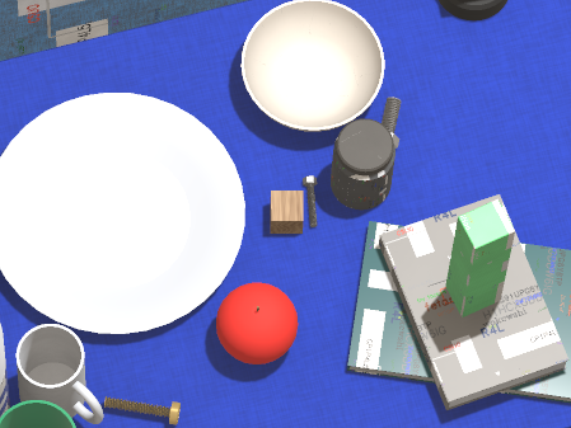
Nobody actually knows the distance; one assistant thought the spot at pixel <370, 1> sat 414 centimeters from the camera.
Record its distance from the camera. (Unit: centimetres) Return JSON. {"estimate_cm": 465}
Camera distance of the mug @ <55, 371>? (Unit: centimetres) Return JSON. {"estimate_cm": 448}
